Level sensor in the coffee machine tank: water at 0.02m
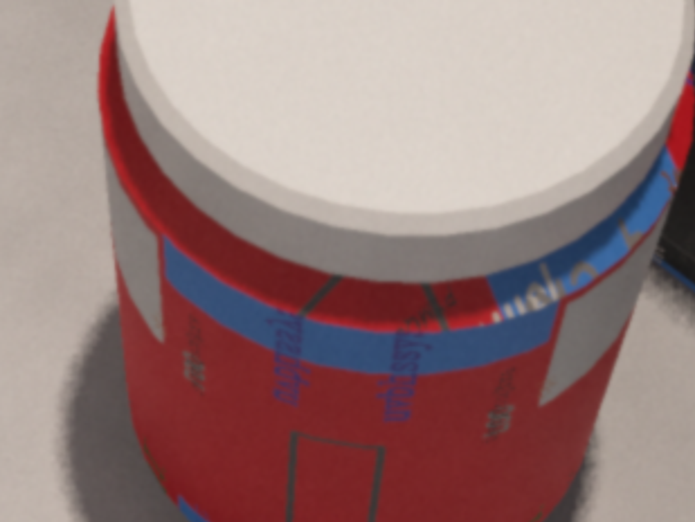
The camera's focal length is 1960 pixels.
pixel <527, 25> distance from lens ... 0.254m
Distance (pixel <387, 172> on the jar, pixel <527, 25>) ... 0.03m
